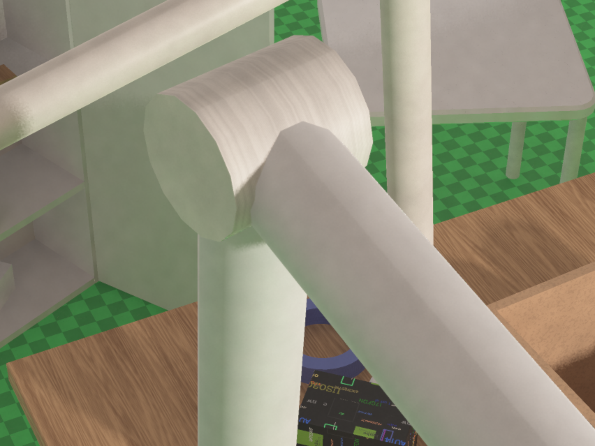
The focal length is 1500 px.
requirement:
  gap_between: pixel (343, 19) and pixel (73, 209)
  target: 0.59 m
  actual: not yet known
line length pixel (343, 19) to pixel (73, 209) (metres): 0.595
